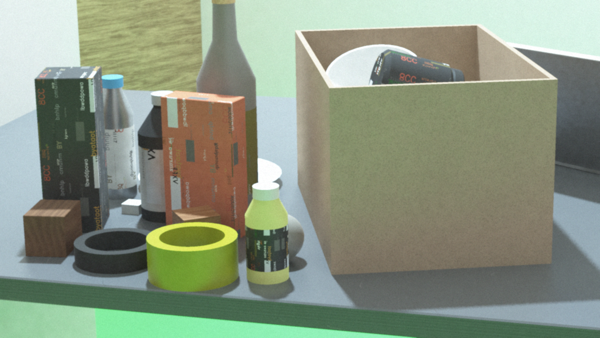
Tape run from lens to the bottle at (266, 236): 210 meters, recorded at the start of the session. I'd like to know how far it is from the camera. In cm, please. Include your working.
210 meters can't be right, so I'll go by the picture.
Actual size: about 11.5 cm
Endpoints: (265, 182), (267, 284)
Size in the image = sqrt((267 - 265)^2 + (284 - 182)^2) = 102 px
Focal length: about 1380 px
Depth = focal length * actual size / size in the image = 1380 * 11.5 / 102 = 155.6 cm
